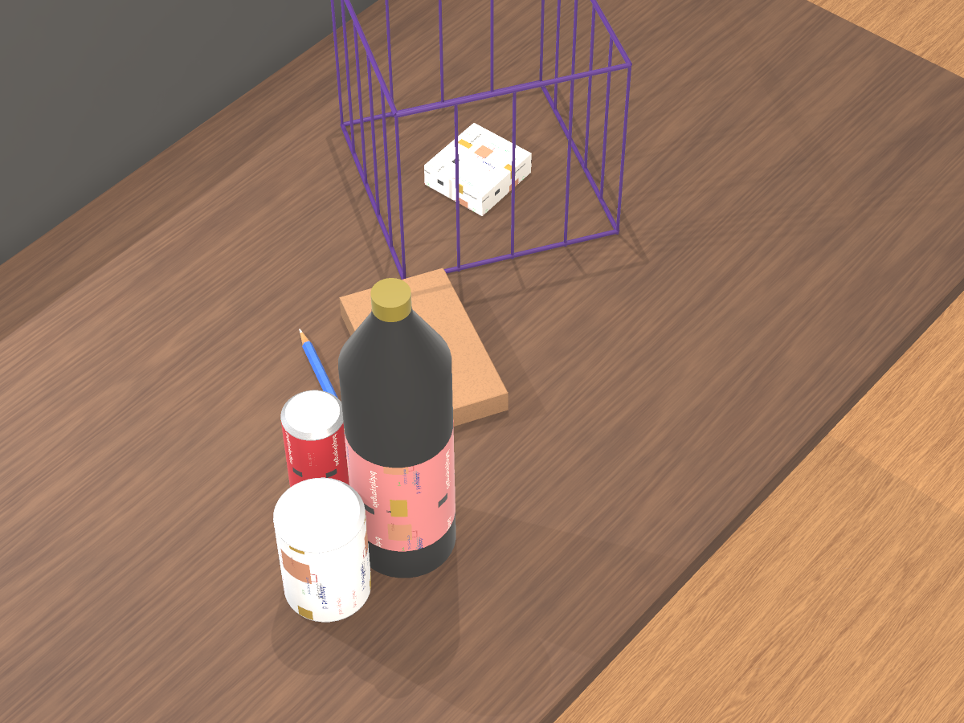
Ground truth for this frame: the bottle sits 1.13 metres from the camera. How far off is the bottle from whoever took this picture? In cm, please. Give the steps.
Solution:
Distance ~ 113.0 cm (from the question)
Answer: 113.0 cm
